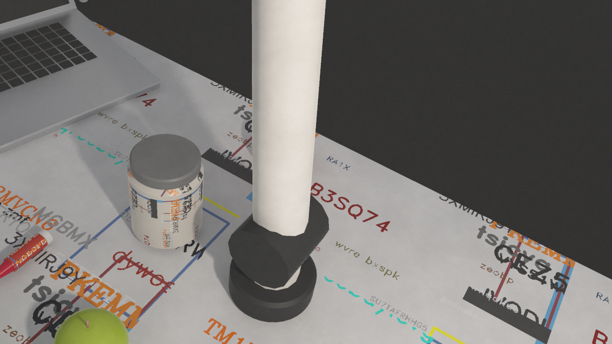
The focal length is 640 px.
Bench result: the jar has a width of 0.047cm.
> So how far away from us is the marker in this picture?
68.5cm
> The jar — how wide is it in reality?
That 0.047cm doesn't fit this picture. I'd estimate 7.8cm.
